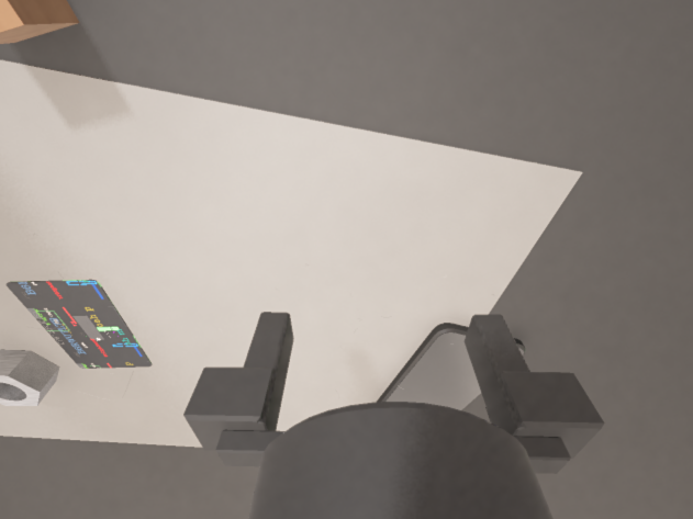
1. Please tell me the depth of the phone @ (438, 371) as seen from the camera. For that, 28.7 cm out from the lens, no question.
28.7 cm from the camera.
